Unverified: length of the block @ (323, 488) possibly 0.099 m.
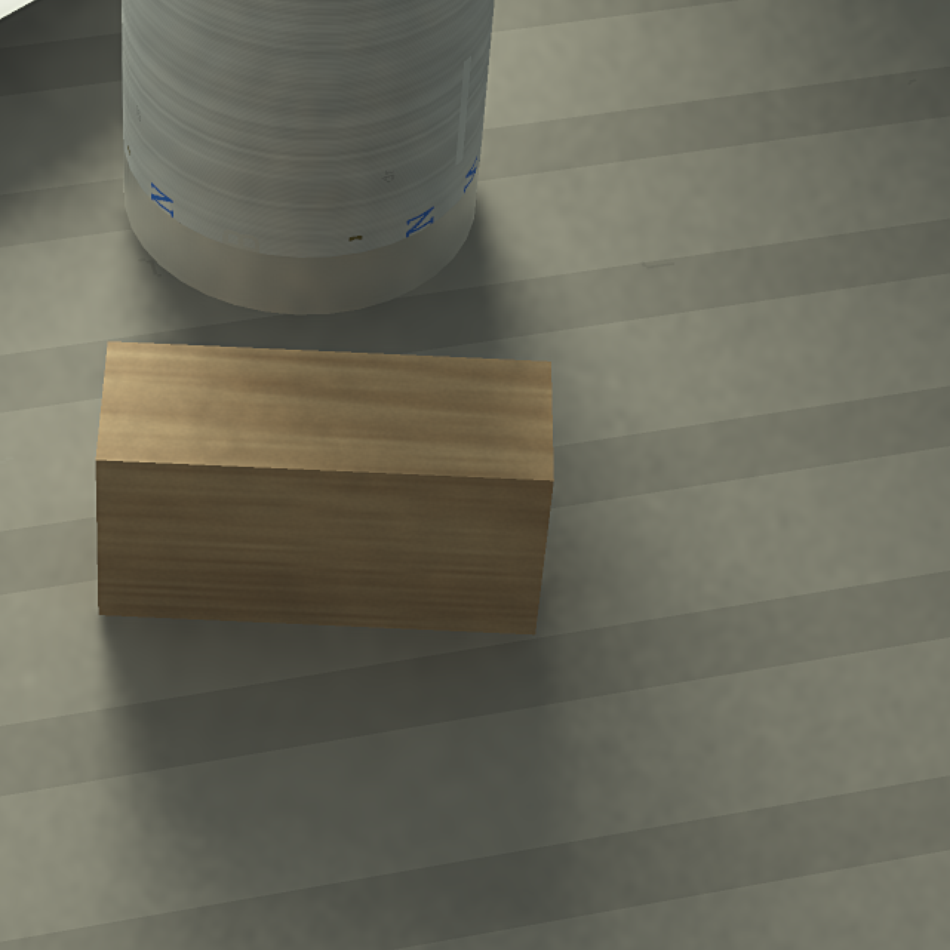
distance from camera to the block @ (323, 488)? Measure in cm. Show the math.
True size ≈ 7.6 cm
Edge pixels: (97, 477), (550, 498)
Size in the image = √((550 - 97)² + (498 - 477)²) = 453 px
Focal length ≈ 3490 px
Depth = focal length · true size / size in the image = 3490 · 7.6 / 453 = 58.6 cm
